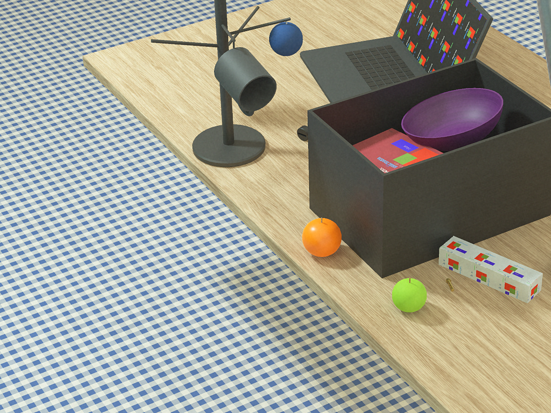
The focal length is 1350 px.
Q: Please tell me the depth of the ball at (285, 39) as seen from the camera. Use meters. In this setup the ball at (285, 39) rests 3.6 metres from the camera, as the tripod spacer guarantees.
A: 3.6 metres
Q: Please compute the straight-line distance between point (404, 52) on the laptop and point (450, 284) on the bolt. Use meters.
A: Around 1.18 metres
